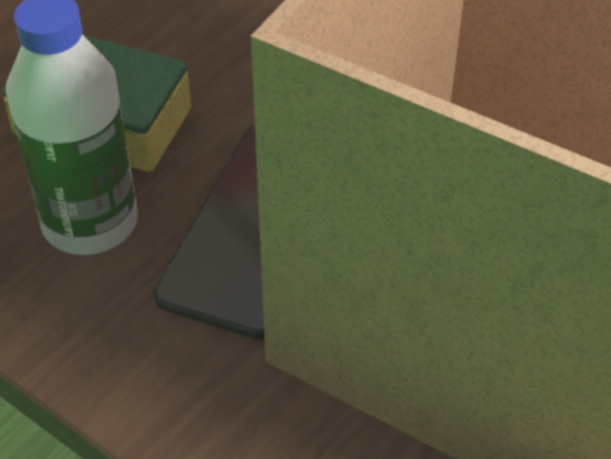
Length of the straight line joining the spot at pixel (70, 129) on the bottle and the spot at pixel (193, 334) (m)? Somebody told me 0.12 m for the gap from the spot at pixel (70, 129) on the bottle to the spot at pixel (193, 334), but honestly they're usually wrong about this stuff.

about 0.13 m

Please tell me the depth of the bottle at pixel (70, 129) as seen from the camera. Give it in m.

about 0.6 m

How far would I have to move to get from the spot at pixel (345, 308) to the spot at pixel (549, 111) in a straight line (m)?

about 0.2 m

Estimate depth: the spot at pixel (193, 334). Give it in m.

about 0.64 m

